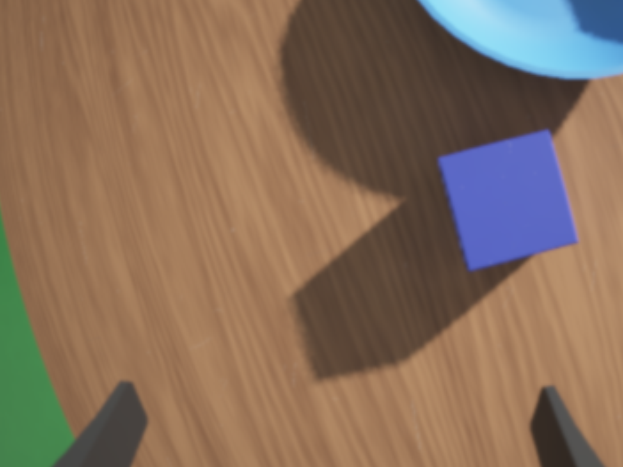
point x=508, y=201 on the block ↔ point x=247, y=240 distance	13.4 cm
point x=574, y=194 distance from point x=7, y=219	36.2 cm
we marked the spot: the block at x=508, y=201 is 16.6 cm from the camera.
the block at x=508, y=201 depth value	16.6 cm
